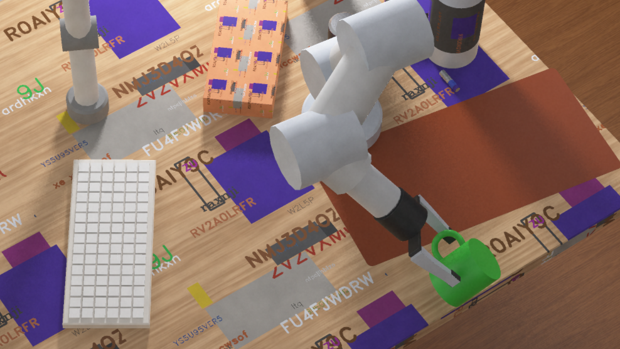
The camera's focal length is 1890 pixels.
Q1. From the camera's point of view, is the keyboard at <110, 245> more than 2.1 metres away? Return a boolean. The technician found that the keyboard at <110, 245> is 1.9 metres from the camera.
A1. false

